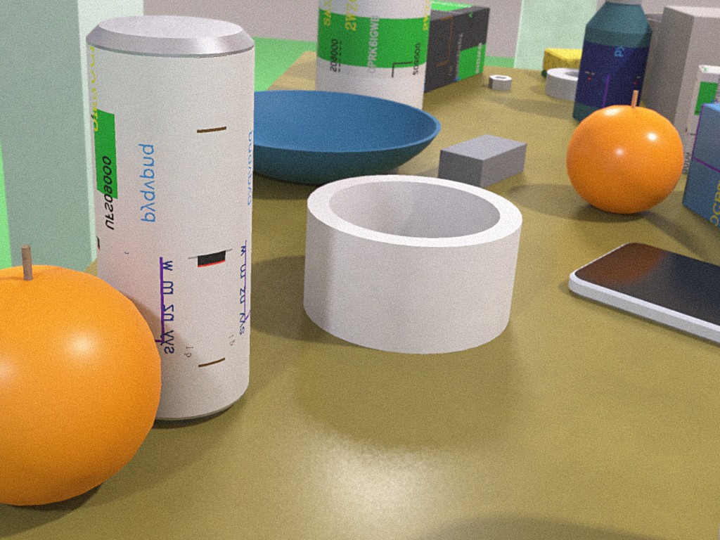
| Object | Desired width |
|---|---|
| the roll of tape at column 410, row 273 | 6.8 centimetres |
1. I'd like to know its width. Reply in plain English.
In reality, the roll of tape at column 410, row 273 is 9.1 centimetres wide.
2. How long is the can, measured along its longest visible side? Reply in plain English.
The span of the can along its longest direction is 13.8 centimetres.
